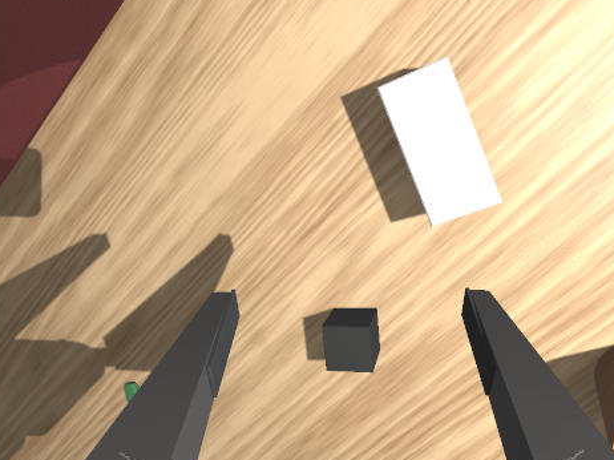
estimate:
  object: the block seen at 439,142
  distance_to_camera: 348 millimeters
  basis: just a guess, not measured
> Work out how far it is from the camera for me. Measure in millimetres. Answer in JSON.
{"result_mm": 295}
